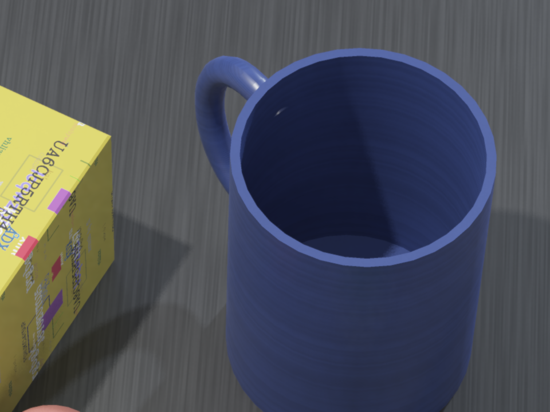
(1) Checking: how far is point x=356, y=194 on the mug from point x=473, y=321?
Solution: About 2.5 inches.
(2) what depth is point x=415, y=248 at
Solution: About 45.6 inches.
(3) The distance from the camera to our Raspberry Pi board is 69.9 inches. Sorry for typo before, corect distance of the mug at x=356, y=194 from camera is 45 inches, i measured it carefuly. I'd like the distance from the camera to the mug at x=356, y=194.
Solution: 45 inches.
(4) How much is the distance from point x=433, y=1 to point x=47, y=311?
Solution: About 7.9 inches.
